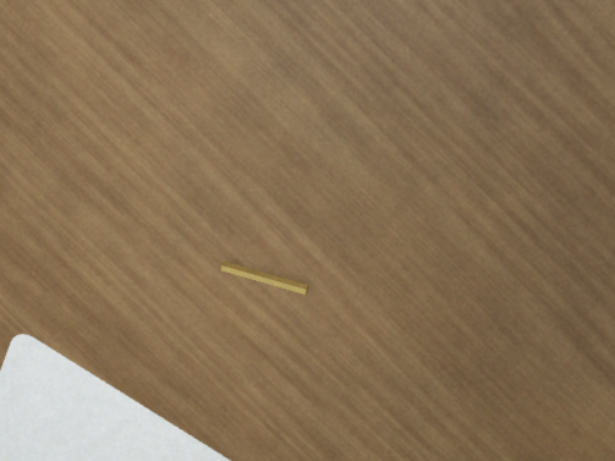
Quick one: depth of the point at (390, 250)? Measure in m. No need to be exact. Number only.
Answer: 0.25
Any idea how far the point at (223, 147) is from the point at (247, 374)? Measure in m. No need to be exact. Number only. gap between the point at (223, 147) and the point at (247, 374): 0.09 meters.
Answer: 0.09
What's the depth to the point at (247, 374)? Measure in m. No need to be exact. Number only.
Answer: 0.26
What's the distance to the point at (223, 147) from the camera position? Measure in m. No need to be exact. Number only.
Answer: 0.23
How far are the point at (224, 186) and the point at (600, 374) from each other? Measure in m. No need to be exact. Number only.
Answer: 0.14
